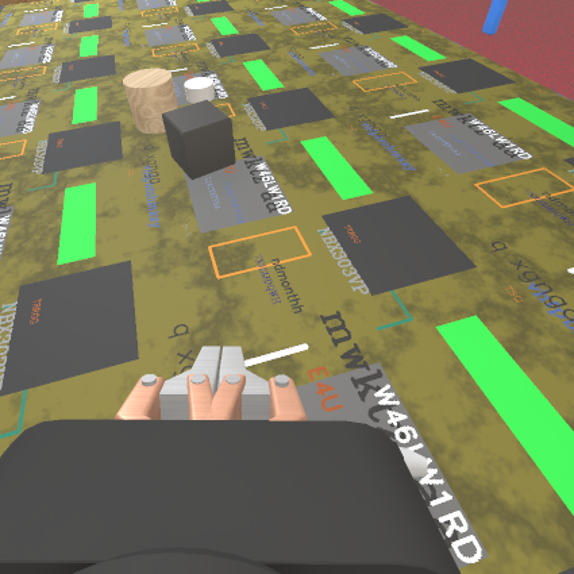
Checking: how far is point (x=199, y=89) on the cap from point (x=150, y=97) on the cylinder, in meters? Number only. 0.072
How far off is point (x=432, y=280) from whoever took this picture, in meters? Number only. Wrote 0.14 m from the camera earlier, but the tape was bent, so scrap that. 0.235
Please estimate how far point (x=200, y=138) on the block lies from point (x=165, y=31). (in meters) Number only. 0.405
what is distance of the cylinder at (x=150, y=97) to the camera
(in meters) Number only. 0.318
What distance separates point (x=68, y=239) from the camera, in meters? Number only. 0.252
